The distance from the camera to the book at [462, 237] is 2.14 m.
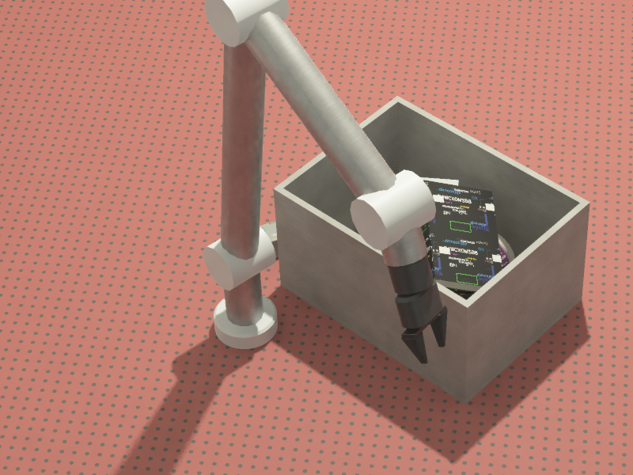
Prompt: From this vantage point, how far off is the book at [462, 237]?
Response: 2.14 m

